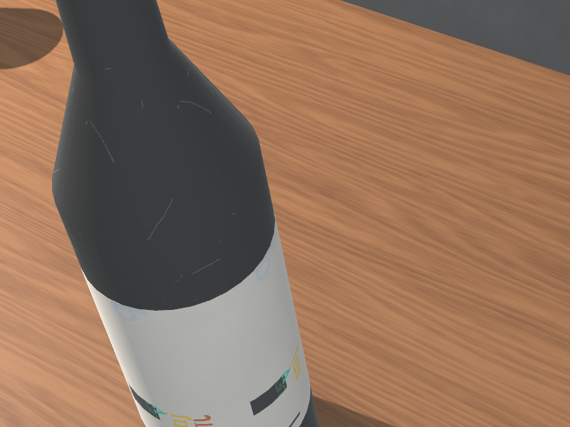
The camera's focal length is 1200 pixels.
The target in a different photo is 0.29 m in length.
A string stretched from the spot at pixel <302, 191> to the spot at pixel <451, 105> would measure 0.11 m.
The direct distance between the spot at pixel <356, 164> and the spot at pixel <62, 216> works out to 0.29 m.
